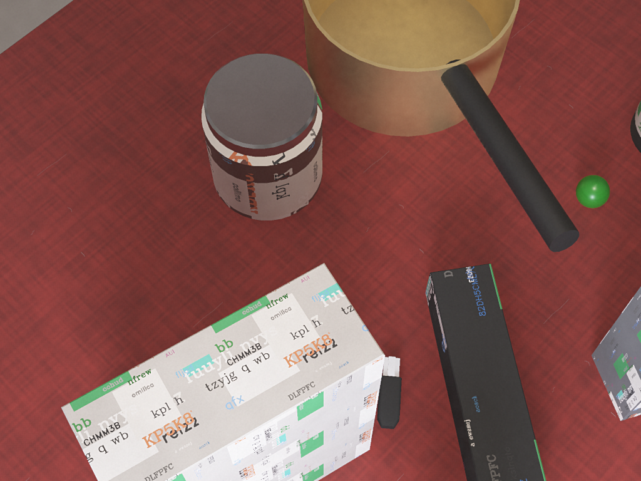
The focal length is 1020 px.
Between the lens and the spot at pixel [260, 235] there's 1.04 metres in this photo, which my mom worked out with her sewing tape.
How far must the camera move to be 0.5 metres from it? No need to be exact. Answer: 0.54 metres.
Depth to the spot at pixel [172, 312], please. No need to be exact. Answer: 1 metre.
